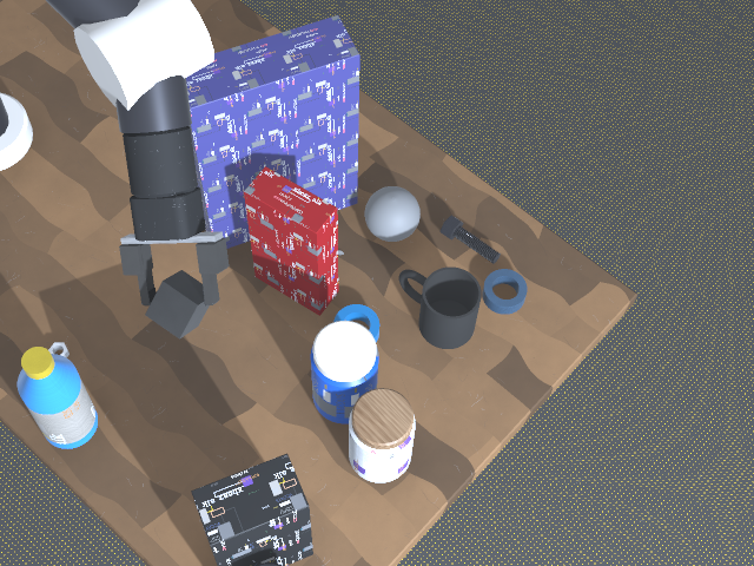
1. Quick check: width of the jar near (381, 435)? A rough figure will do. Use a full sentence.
The width of the jar near (381, 435) is 7 centimeters.
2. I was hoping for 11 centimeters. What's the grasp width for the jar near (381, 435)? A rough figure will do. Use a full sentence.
The jar near (381, 435) measures 7 centimeters across.
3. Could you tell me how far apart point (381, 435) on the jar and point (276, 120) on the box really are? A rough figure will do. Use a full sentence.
The 3D distance between point (381, 435) on the jar and point (276, 120) on the box comes to 35 centimeters.
